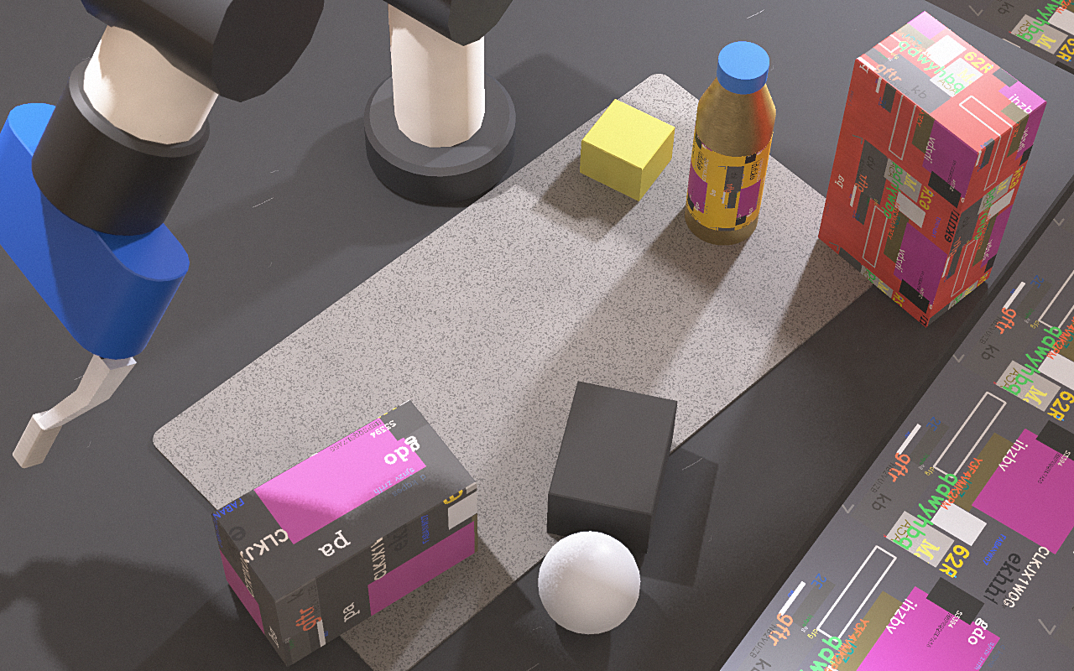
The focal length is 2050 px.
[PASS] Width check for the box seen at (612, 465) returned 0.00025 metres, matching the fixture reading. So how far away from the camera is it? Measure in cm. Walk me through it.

0.00025 metres can't be right, so I'll go by the picture.
True size ~ 6.1 cm
Edges: (557, 454), (663, 478)
Apparent size = sqrt((663 - 557)**2 + (478 - 454)**2) = 109 px
Distance = focal length * true size / apparent size = 2050 * 6.1 / 109 = 114.7 cm
